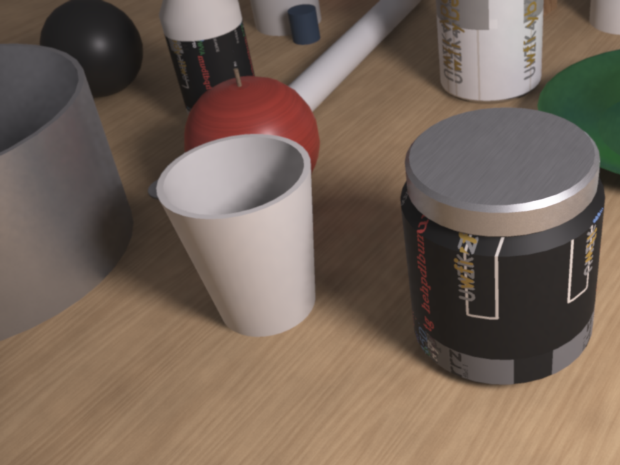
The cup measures 61 mm across.
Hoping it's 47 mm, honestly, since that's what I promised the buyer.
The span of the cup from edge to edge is 61 mm.
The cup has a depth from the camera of 334 mm.
